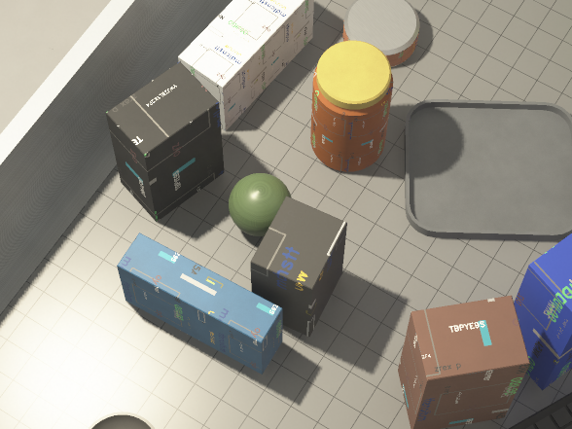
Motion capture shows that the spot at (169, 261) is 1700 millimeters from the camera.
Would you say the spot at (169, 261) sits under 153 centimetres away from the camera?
No.
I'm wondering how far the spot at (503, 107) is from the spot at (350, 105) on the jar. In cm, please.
29 centimetres.
